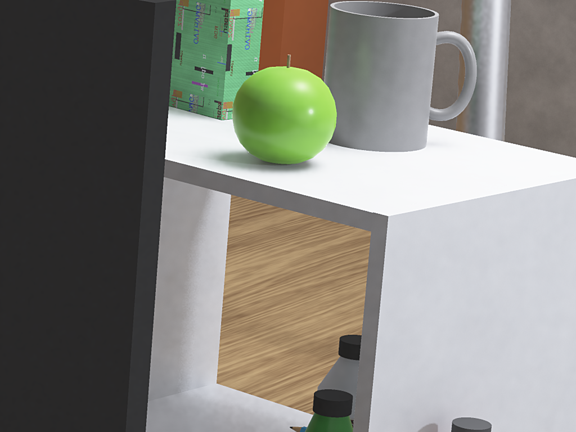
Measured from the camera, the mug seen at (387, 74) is 2.01 meters away.
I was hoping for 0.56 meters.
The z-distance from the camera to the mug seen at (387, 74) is 2.01 meters.
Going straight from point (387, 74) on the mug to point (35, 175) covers 0.68 meters.
